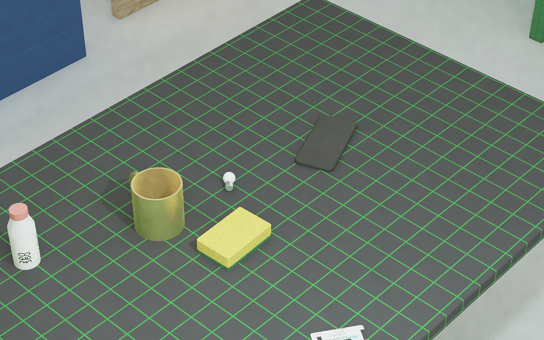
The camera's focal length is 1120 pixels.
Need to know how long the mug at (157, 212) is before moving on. 0.13 m
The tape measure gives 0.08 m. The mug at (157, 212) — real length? 0.08 m
